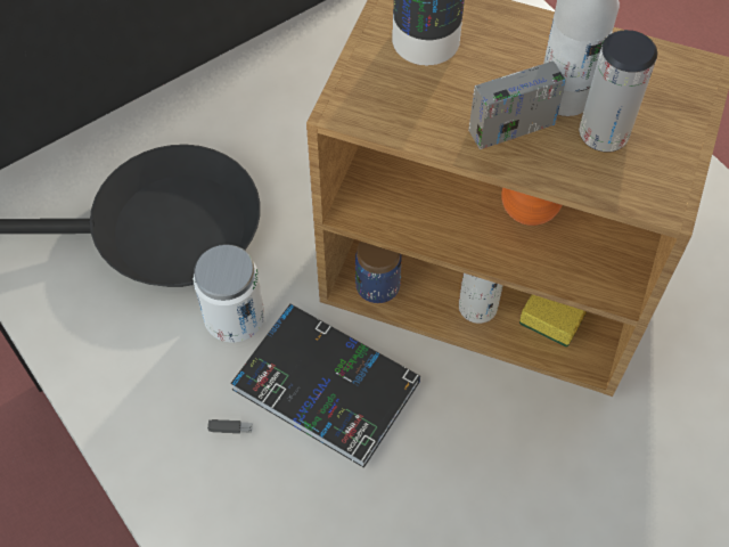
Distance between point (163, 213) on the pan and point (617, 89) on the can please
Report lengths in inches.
29.7
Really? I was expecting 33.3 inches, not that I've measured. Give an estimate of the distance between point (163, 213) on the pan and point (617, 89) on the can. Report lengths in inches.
29.7
